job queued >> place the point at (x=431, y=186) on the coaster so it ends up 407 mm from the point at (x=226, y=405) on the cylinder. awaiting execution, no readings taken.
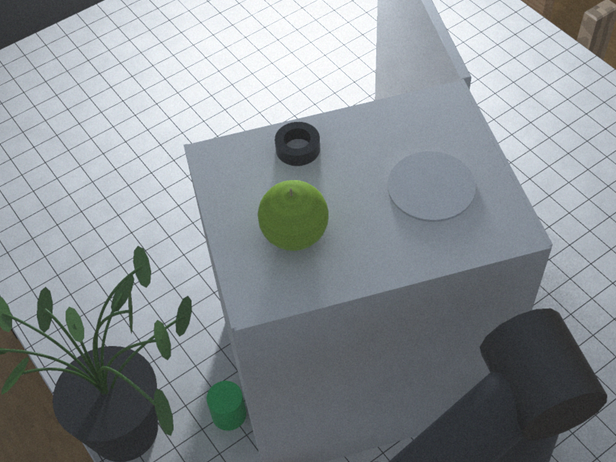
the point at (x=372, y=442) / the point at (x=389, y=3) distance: 669 mm.
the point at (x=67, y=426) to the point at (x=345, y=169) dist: 522 mm.
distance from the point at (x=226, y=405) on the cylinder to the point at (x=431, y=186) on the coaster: 476 mm.
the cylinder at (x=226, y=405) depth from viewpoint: 1287 mm.
